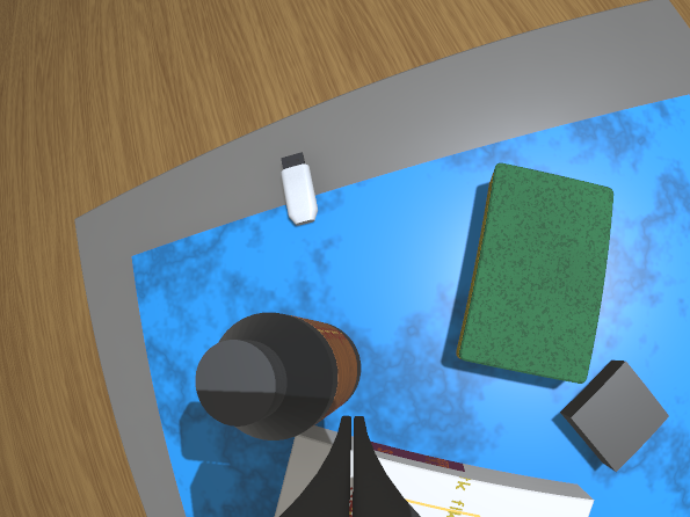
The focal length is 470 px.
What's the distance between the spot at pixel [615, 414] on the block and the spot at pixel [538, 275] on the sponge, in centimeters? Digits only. 8.8
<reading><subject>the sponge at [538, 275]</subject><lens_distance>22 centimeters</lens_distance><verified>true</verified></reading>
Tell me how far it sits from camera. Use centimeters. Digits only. 22
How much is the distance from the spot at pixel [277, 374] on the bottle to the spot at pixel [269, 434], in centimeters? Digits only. 3.8
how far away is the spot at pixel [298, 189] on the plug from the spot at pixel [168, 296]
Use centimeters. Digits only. 10.8
